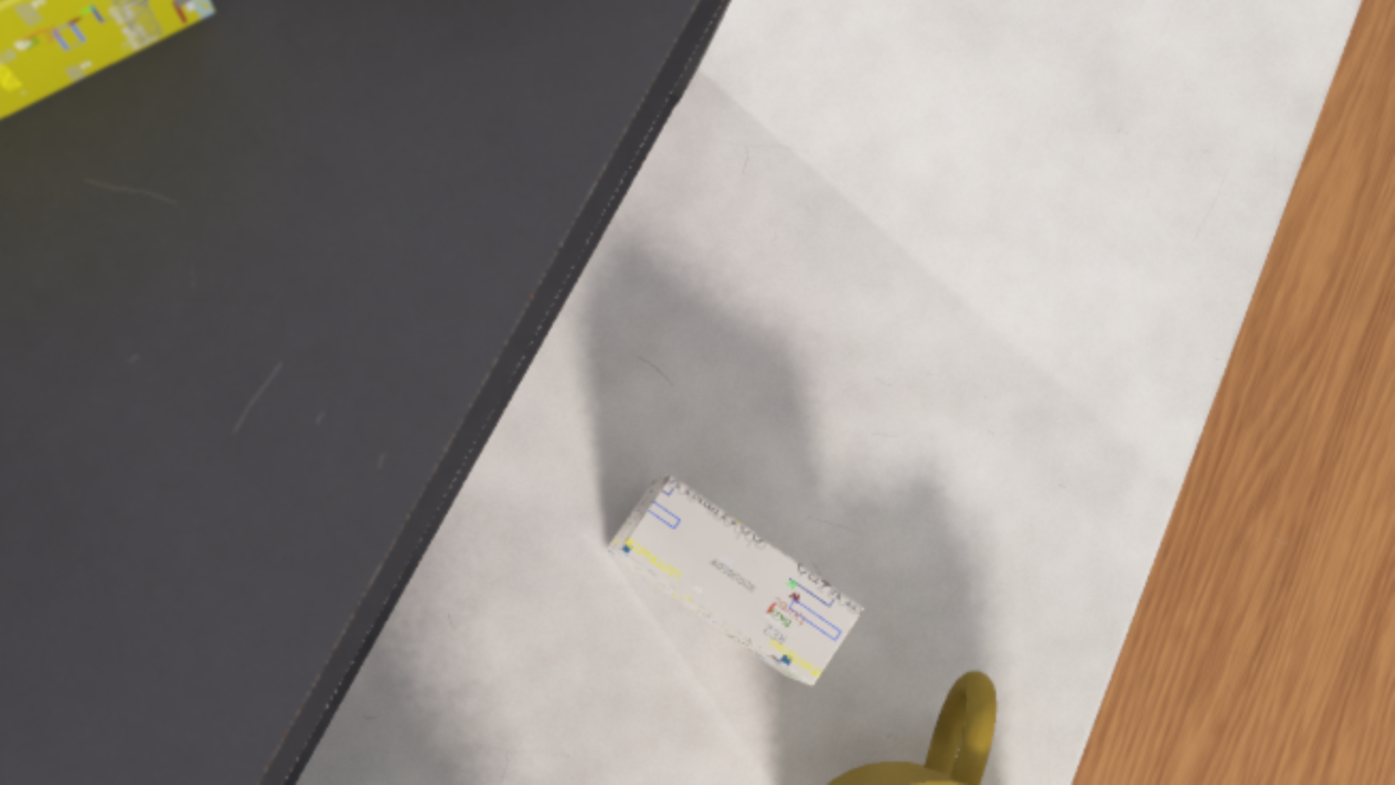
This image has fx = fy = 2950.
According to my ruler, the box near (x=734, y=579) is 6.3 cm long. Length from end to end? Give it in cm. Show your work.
Physical size ≈ 6.3 cm (given)
So the length is 6.3 cm.
